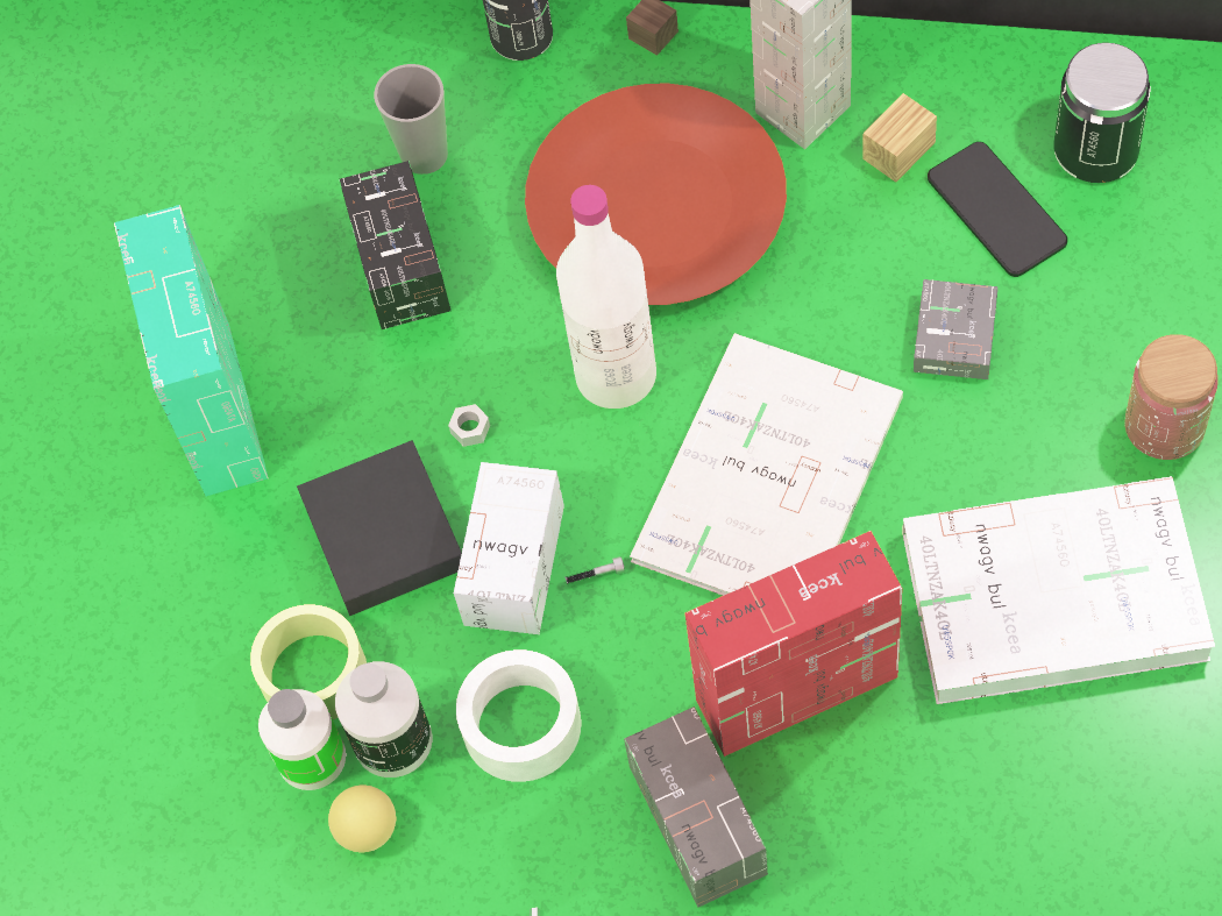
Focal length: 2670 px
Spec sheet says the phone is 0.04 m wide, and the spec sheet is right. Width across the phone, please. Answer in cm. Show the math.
Real span: about 4.0 cm (from the question)
No estimate is needed, so the answer is 4.0 cm.
